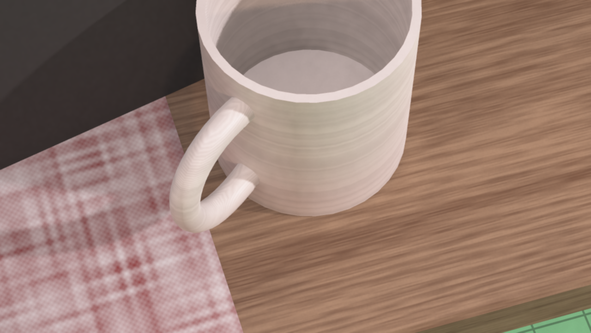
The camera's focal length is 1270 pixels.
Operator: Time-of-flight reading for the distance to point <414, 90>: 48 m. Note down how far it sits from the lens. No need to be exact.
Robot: I think there's been a mix-up: it looks like 48 centimeters, not 48 m.
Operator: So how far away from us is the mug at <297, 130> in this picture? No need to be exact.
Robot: 40 centimeters.
